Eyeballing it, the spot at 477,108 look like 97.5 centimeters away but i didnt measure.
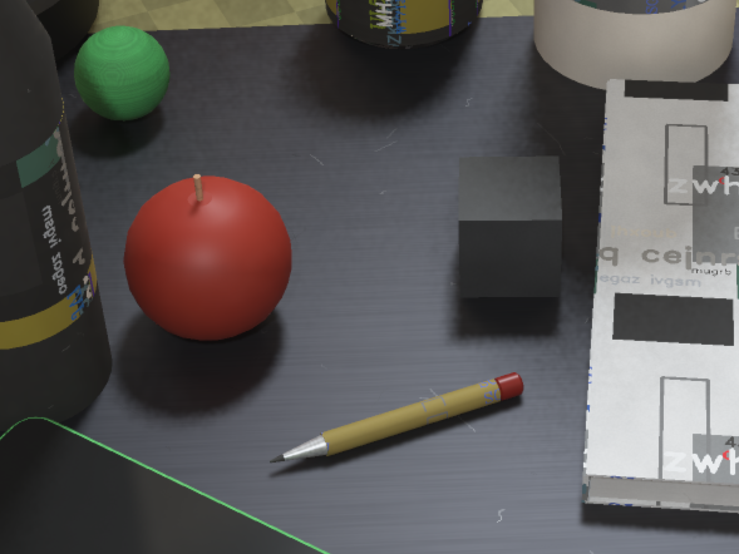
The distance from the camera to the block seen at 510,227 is 67 centimeters.
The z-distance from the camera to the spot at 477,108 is 78.2 centimeters.
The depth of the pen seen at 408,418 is 63.8 centimeters.
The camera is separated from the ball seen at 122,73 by 75.9 centimeters.
